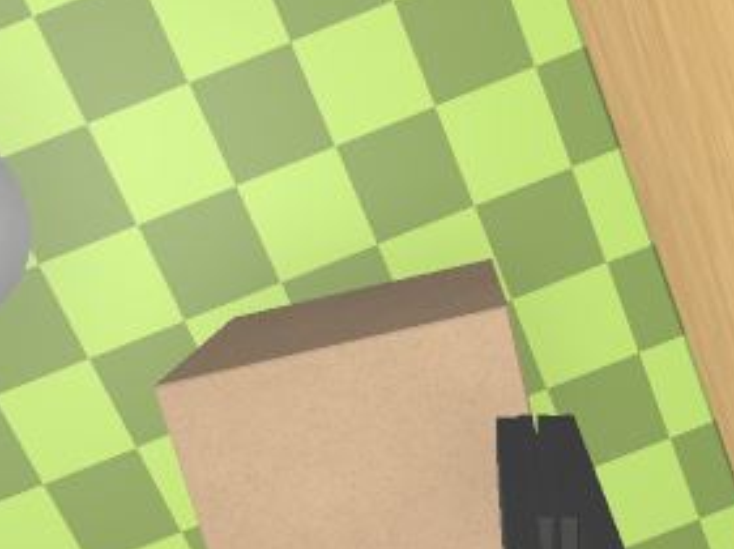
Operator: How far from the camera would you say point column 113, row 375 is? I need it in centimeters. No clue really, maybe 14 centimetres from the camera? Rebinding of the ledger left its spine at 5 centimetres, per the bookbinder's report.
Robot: Depth: 25.9 cm.
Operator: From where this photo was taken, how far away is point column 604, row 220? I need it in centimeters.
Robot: Depth: 22.3 cm.
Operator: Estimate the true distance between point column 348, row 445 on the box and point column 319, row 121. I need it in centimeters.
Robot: approx 11.2 cm
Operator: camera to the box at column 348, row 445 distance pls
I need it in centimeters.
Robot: The box at column 348, row 445 sits about 18.1 cm away.
